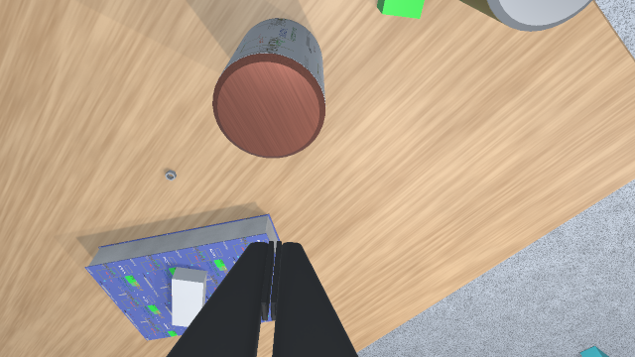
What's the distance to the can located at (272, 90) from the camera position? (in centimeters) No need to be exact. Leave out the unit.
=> 24
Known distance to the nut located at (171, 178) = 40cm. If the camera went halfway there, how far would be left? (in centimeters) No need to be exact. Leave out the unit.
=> 20
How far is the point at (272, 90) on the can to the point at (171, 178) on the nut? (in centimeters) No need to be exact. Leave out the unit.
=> 22
